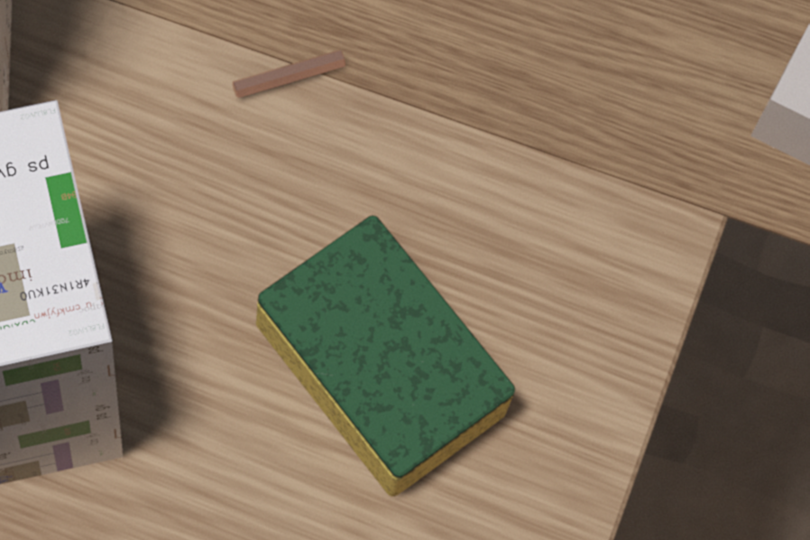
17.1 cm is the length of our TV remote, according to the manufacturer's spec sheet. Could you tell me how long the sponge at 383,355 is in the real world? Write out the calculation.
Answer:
Distance from the camera ≈ 104.1 cm
Endpoints: (309, 258), (458, 450)
Size in pixels = √((458 − 309)² + (450 − 258)²) = 243 px
Focal length ≈ 2490 px
Actual size = distance from the camera × size in pixels ÷ focal length = 104.1 × 243 ÷ 2490 = 10.2 cm
